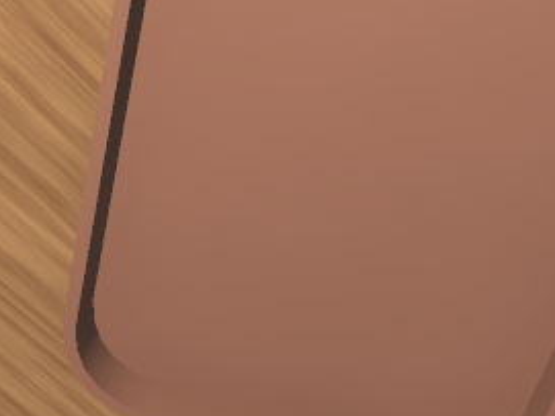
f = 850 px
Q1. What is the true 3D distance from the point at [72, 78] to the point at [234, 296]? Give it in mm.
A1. Approx. 102 millimeters

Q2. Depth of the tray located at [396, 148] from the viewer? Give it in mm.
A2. Approx. 305 millimeters

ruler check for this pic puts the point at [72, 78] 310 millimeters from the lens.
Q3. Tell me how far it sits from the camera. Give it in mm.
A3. 310 millimeters

